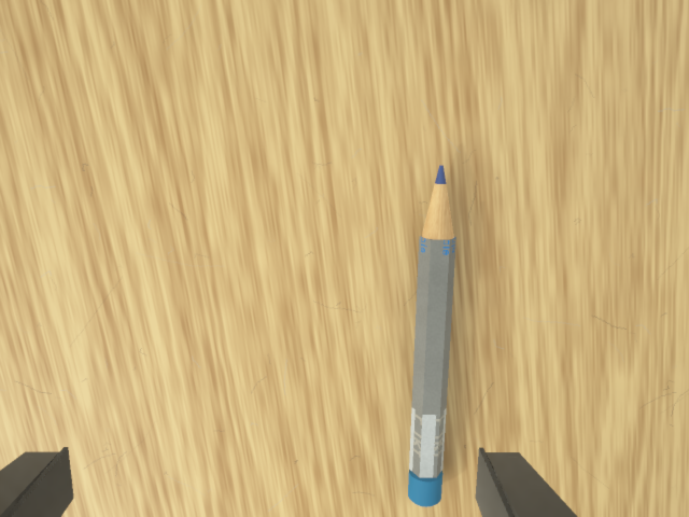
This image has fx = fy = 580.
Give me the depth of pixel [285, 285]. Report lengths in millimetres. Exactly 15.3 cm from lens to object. Depth: 153 mm.
